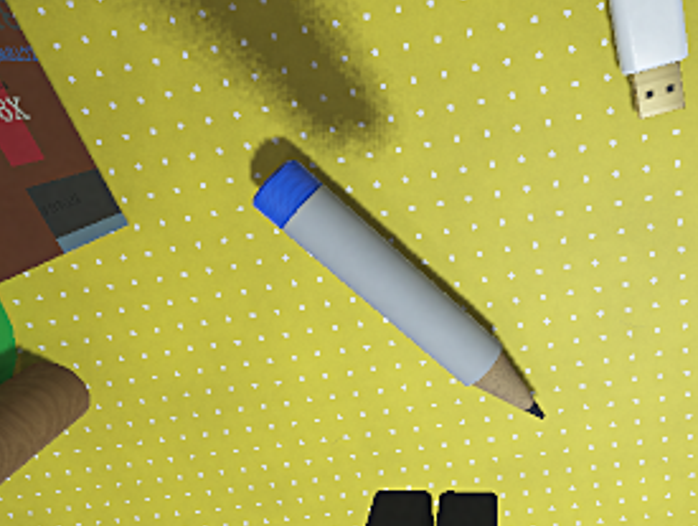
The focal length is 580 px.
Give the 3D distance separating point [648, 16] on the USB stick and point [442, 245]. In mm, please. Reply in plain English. The vector from point [648, 16] on the USB stick to point [442, 245] has a length of 83 mm.
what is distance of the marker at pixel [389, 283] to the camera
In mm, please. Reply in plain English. The marker at pixel [389, 283] has a depth from the camera of 169 mm.
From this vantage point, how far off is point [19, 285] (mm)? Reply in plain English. The z-distance from the camera to point [19, 285] is 225 mm.
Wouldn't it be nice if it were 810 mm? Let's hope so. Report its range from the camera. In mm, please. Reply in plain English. The camera sees point [19, 285] at a depth of 225 mm.
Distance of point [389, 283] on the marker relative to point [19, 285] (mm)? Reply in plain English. From point [389, 283] on the marker to point [19, 285] it is 130 mm.
